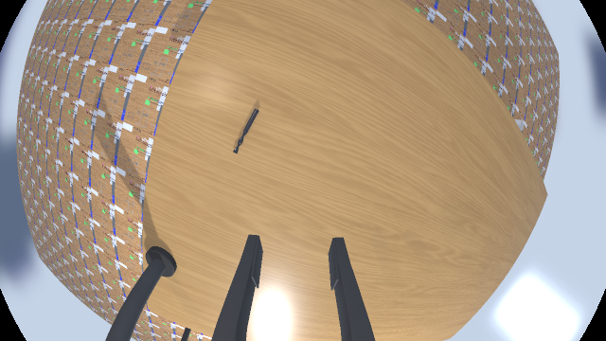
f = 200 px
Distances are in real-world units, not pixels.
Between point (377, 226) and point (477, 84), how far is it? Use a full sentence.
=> Measured point to point, point (477, 84) and point (377, 226) are 46.1 cm apart.
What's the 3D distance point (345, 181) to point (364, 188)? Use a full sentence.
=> The 3D distance between point (345, 181) and point (364, 188) comes to 4.5 cm.
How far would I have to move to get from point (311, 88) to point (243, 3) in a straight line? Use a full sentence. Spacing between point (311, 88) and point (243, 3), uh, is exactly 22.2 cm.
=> The distance from point (311, 88) to point (243, 3) is 22.2 cm.
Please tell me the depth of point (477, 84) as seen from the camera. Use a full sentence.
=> The camera sees point (477, 84) at a depth of 35.6 cm.
